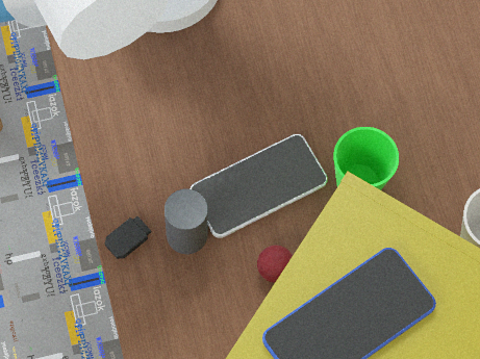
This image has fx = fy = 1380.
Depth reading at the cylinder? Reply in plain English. The cylinder sits 1.41 meters from the camera.
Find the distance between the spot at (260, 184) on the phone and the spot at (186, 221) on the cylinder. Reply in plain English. The distance from the spot at (260, 184) on the phone to the spot at (186, 221) on the cylinder is 0.13 meters.
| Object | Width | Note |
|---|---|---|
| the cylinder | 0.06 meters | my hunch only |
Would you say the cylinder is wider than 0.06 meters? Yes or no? No.
